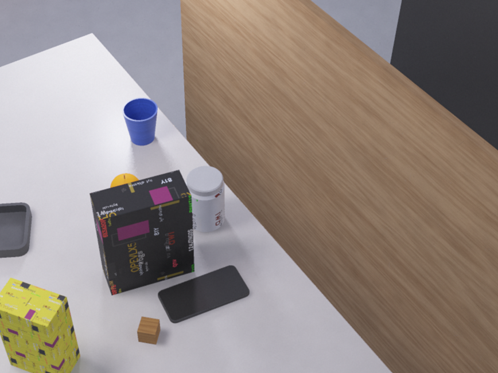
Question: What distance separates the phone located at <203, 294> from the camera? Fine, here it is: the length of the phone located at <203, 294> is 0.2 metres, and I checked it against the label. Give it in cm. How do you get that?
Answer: Physical size = 20.0 cm (as stated)
Opposite edges: (163, 308), (242, 279)
Size in pixels = √((242 − 163)² + (308 − 279)²) = 84 px
Focal length ≈ 840 px
Depth = focal length × physical size / size in pixels = 840 × 20.0 / 84 = 200.0 cm
